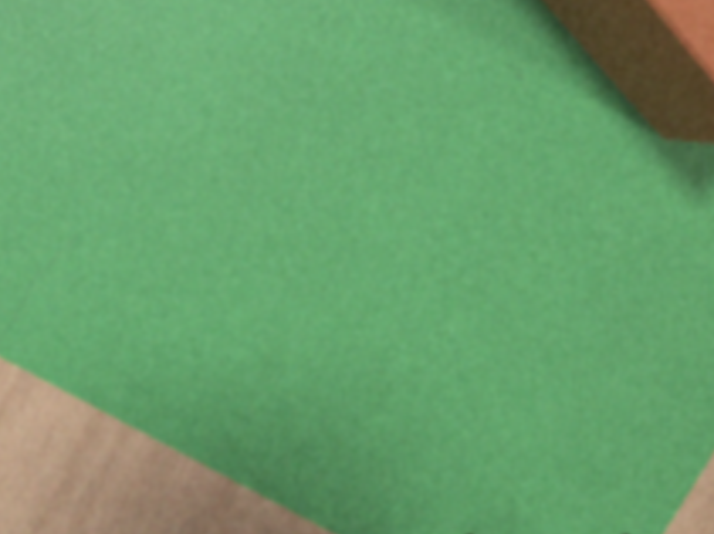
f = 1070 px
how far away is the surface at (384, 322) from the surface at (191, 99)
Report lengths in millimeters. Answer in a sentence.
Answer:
Measured point to point, the surface at (191, 99) and the surface at (384, 322) are 54 millimetres apart.
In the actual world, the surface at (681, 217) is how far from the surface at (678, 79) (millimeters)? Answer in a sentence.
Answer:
The 3D distance between the surface at (681, 217) and the surface at (678, 79) comes to 44 millimetres.
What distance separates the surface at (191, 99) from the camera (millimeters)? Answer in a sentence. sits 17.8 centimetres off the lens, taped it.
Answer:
The camera depth at the surface at (191, 99) is 178 millimetres.
